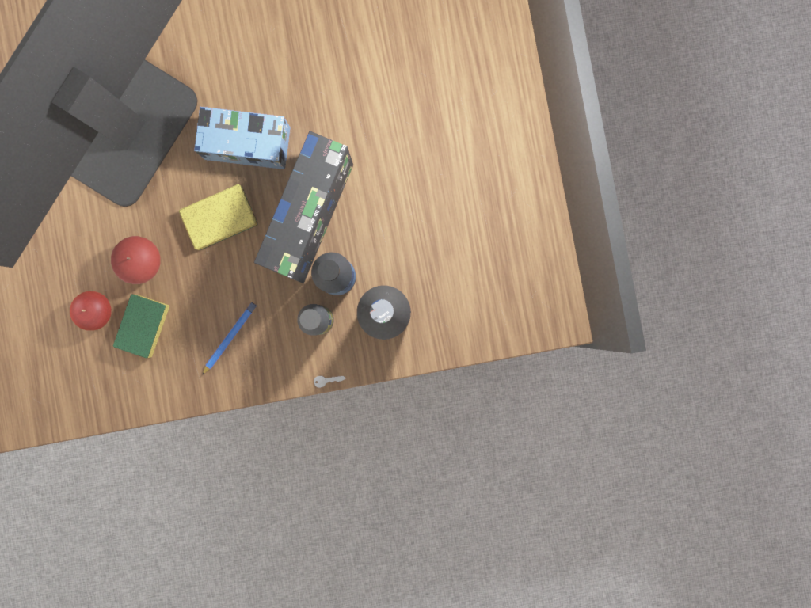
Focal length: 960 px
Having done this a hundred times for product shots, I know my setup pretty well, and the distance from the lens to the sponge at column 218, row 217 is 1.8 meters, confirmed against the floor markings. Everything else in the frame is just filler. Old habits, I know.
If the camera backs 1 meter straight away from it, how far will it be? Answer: 2.8 meters.
